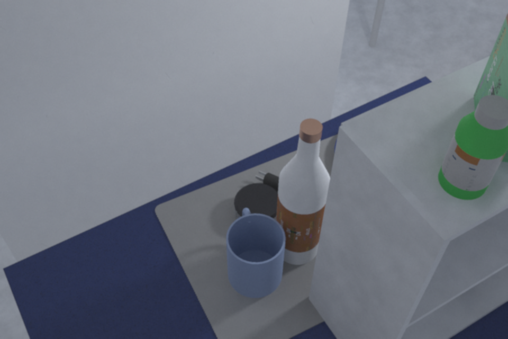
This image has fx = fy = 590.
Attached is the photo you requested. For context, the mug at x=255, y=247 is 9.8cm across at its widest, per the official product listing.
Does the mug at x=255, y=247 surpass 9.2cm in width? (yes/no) yes
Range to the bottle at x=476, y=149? 60.2cm from the camera.
